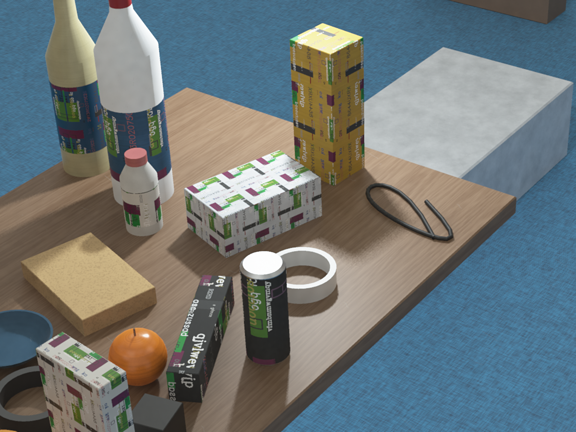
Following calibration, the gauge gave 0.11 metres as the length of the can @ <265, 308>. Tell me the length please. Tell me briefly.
0.11 metres end to end.
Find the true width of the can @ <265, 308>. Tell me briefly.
0.04 metres wide.
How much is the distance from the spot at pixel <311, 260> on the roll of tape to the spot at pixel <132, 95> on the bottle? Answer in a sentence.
I get 0.26 metres.
